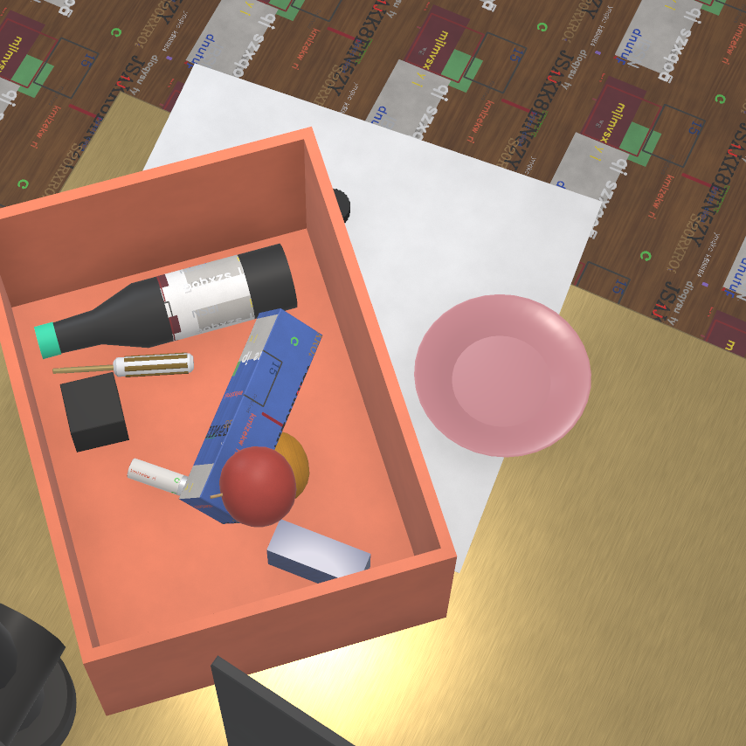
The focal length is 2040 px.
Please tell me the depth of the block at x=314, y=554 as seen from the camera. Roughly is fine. 1.7 metres.
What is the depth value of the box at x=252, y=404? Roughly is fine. 1.7 metres.
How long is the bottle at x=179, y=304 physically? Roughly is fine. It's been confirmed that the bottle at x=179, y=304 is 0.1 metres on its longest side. 0.1 metres.
